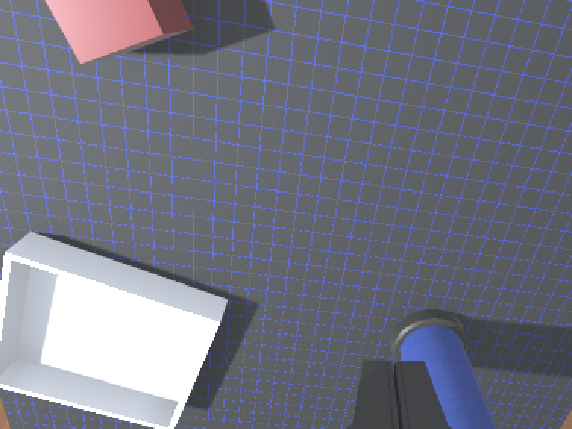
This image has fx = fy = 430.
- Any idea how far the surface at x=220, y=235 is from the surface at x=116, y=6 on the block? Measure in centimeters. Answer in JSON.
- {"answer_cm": 22.7}
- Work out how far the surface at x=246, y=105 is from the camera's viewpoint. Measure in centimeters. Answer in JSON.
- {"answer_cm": 39.9}
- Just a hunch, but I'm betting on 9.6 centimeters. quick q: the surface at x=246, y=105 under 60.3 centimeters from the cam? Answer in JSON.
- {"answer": true}
